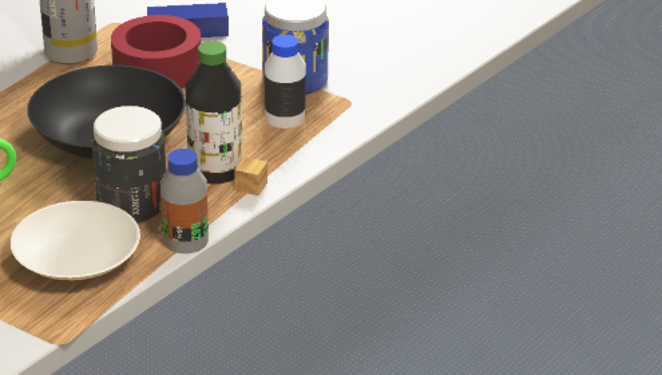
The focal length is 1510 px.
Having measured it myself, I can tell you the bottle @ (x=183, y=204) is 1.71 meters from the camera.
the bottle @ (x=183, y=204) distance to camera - 1.71 meters
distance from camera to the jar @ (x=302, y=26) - 1.99 meters
